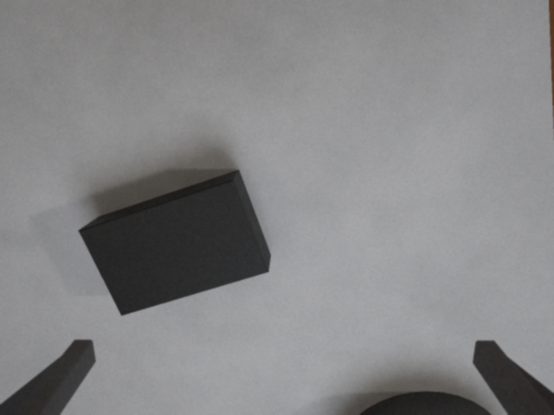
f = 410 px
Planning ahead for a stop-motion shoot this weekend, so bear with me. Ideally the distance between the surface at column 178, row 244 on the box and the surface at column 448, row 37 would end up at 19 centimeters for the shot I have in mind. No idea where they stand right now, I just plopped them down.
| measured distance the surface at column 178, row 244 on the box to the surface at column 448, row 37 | 14.5 centimeters. |
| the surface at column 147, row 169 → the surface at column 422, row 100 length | 12.9 centimeters. |
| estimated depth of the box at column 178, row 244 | 18.2 centimeters. |
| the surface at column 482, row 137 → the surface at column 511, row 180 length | 2.5 centimeters. |
